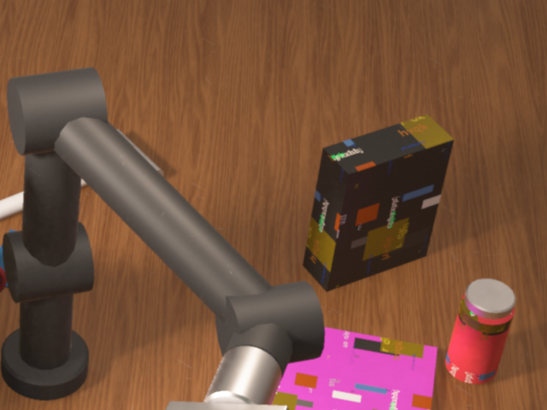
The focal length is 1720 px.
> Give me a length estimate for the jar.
Approx. 0.14 meters.
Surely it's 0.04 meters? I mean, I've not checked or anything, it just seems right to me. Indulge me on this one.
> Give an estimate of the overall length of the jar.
Approx. 0.14 meters.
